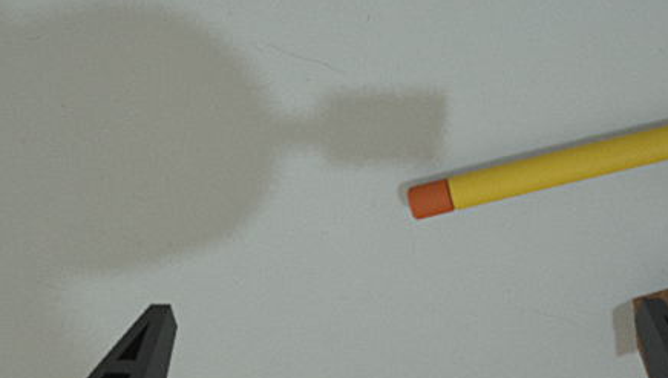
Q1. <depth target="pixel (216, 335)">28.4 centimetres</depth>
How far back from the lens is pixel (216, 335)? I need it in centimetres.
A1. Along the camera's viewing axis, pixel (216, 335) is 28.4 centimetres out.

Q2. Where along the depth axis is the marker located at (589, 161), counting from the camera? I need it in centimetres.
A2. The marker located at (589, 161) sits 21.1 centimetres from the camera.

